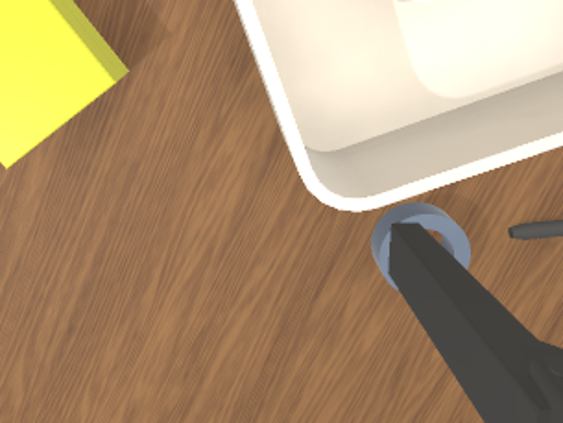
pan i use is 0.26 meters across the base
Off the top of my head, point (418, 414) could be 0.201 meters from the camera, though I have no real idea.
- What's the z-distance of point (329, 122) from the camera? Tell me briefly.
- Roughly 0.337 meters.
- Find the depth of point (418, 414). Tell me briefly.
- About 0.414 meters from the camera.
